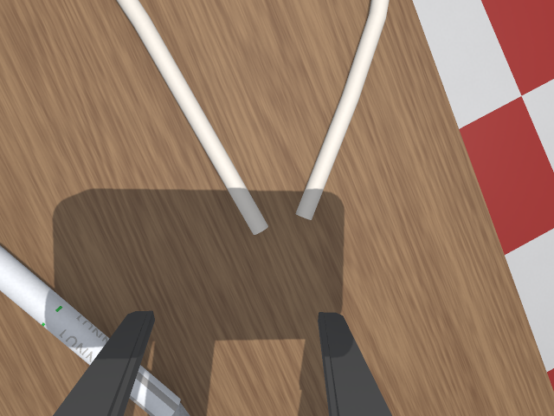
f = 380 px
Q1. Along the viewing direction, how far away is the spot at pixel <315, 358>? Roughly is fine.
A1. 12 centimeters

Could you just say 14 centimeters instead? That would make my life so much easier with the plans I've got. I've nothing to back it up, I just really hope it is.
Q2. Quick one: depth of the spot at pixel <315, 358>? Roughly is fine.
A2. 12 centimeters

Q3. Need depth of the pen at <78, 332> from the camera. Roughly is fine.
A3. 11 centimeters

